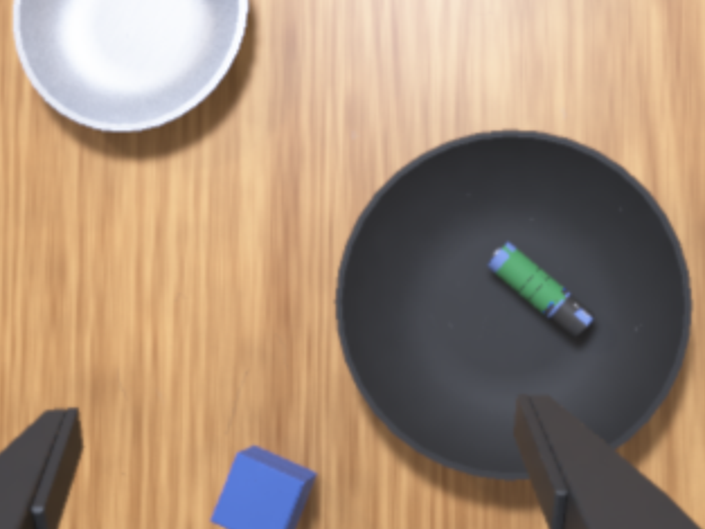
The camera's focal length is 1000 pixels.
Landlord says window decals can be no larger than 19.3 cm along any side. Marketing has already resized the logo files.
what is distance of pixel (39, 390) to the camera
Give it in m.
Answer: About 0.492 metres
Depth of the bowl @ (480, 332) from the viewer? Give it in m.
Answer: About 0.457 metres
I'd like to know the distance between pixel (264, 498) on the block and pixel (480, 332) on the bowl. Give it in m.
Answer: About 0.123 metres
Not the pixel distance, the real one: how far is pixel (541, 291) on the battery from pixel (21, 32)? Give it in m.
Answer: About 0.277 metres
